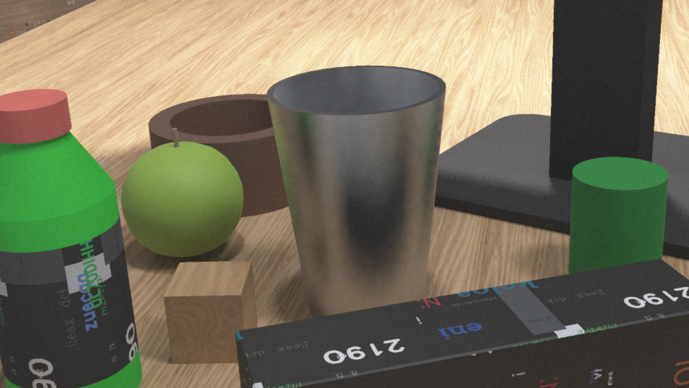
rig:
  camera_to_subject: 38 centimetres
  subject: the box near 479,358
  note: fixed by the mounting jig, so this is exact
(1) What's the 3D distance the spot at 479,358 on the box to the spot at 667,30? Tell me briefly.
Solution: Straight line: 72.1 centimetres.
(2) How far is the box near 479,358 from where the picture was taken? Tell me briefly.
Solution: 38 centimetres, going by the figure you gave.
